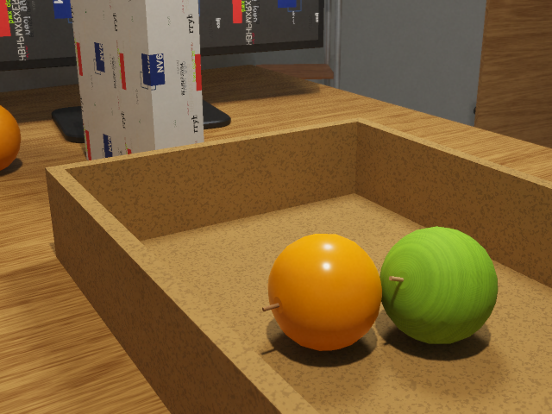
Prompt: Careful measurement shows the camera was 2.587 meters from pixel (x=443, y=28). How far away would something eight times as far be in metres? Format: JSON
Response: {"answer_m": 20.696}

